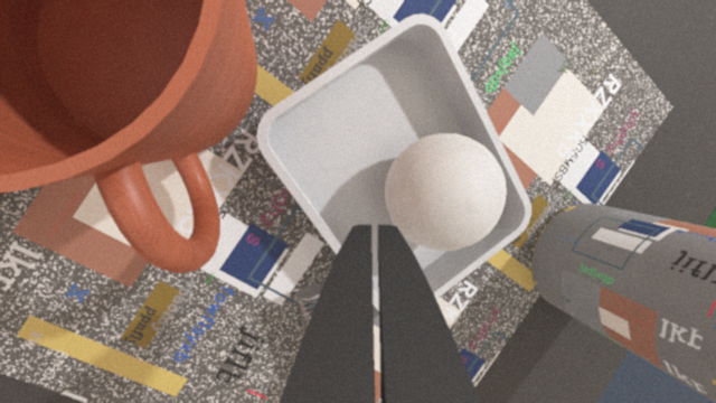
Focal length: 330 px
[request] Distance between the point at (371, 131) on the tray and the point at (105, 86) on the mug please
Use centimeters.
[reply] 12.3 cm
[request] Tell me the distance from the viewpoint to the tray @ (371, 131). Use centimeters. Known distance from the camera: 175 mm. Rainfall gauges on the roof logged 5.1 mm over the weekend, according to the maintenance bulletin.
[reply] 17.5 cm
